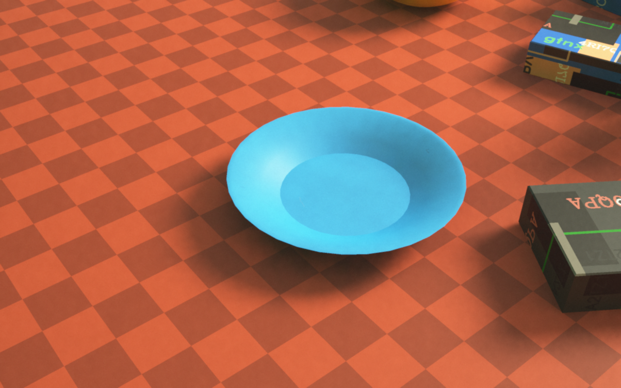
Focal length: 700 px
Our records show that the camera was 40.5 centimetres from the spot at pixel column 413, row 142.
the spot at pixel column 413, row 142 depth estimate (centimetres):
40.5
